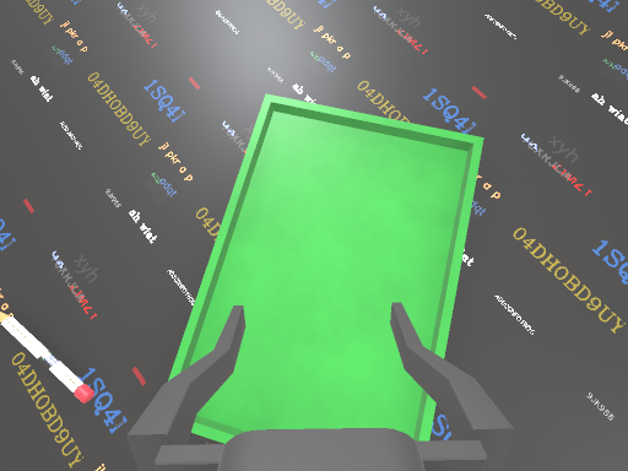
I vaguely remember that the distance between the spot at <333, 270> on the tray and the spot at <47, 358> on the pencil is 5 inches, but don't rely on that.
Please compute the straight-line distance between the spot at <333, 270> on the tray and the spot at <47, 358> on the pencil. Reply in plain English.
The distance from the spot at <333, 270> on the tray to the spot at <47, 358> on the pencil is 8.1 inches.
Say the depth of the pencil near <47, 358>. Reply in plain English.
The scene depth at the pencil near <47, 358> is 9.4 inches.
